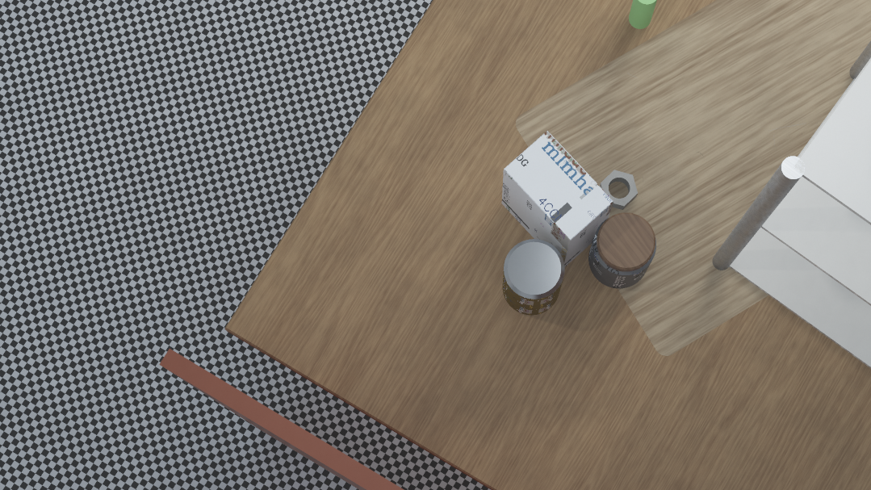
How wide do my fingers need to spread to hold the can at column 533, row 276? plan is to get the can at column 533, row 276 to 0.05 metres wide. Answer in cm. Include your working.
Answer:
Depth ≈ 179.2 cm
Opposite edges: (504, 270), (561, 284)
Size in the image = √((561 - 504)² + (284 - 270)²) = 59 px
Focal length ≈ 1660 px
Real size = depth · size in the image / focal length = 179.2 · 59 / 1660 = 6.4 cm
